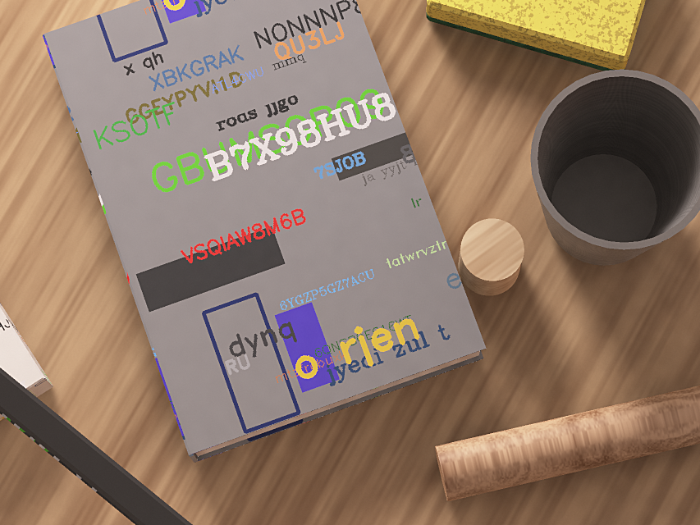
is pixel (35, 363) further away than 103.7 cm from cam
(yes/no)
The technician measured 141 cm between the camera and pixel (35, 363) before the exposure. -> Yes.
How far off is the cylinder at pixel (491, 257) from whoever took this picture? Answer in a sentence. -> The camera is 140.3 cm from the cylinder at pixel (491, 257).
